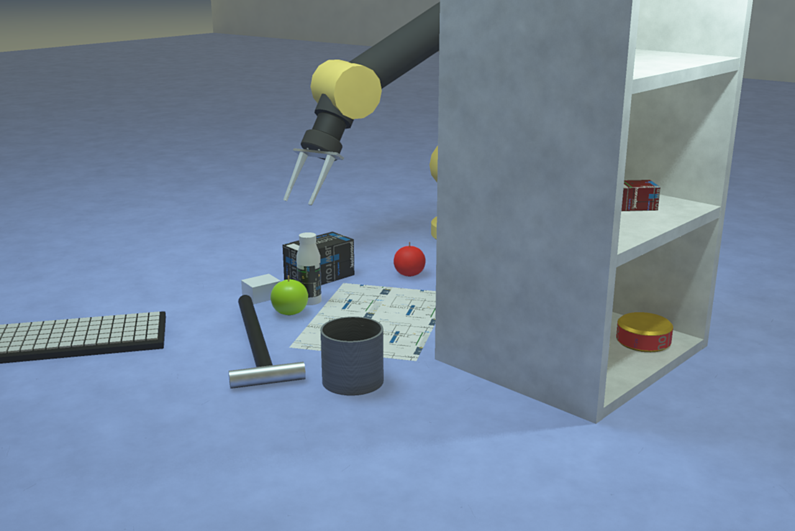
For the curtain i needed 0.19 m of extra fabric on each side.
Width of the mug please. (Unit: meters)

About 0.09 m.

